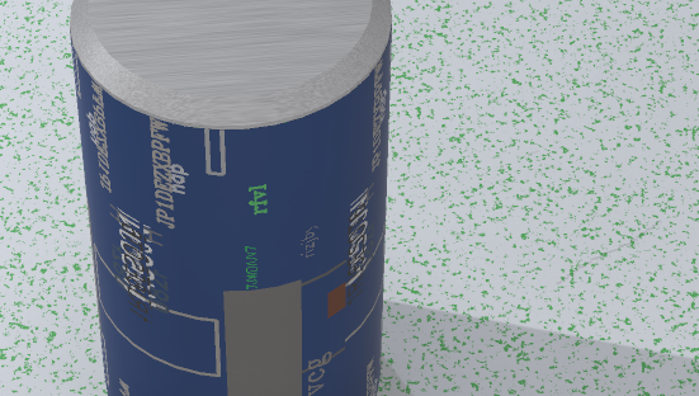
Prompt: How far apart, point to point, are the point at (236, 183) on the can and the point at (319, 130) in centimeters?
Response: 2 cm

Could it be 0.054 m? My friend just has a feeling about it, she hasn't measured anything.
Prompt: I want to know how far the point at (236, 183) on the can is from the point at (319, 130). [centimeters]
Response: About 2 cm.

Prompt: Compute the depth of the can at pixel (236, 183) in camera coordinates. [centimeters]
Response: 46.1 cm, roughly.

